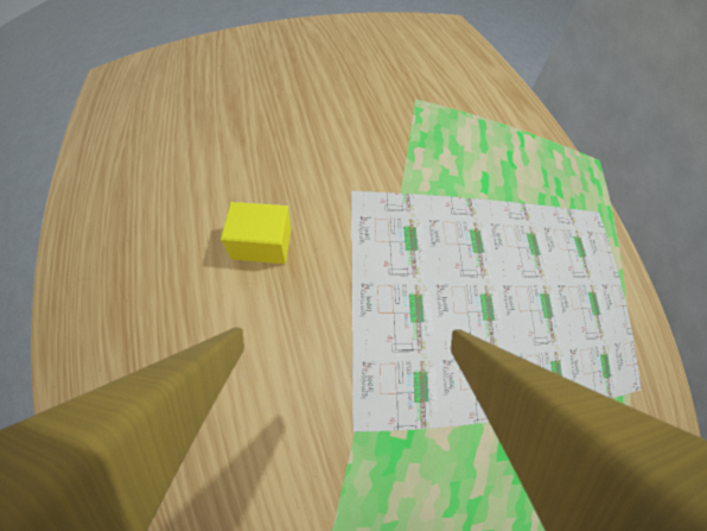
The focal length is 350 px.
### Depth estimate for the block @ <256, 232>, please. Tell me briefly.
Roughly 25.8 cm from the viewpoint.

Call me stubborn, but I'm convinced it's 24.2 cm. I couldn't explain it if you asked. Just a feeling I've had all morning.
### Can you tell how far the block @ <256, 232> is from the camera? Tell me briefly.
About 25.8 cm from the camera.

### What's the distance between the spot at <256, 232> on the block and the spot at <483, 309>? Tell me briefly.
Around 19.7 cm, point to point.

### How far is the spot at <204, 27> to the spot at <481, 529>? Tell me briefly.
Somewhere around 232.1 cm.

